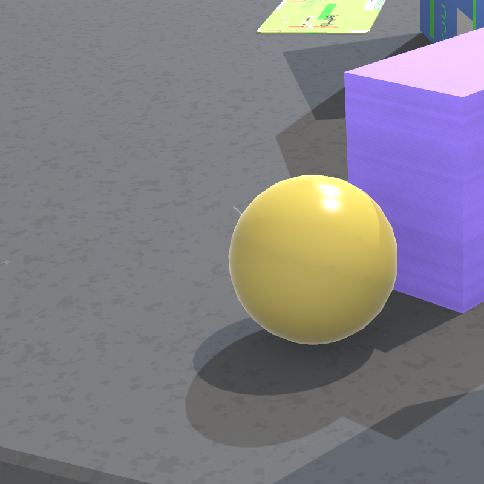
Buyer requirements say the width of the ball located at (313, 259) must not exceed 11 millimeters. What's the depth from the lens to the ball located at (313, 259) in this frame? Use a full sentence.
Along the camera's viewing axis, the ball located at (313, 259) is 271 millimeters out.
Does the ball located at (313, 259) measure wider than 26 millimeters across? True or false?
true
